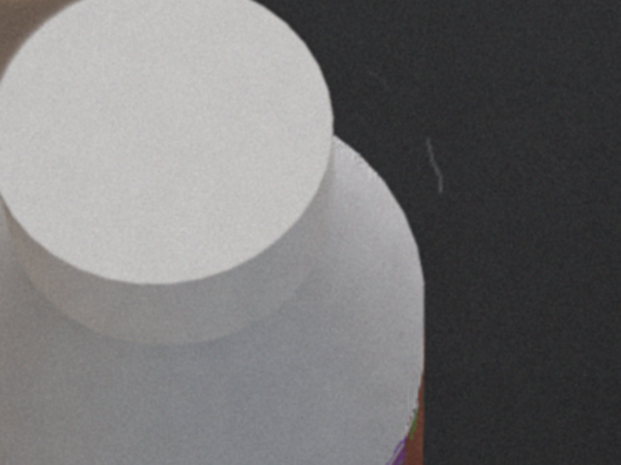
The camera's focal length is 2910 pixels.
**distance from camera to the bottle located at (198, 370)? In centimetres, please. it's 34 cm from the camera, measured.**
34 cm

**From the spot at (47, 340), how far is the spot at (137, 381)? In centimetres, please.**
1.2 cm

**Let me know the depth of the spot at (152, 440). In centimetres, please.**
34.7 cm

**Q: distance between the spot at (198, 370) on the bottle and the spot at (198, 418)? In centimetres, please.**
0.8 cm

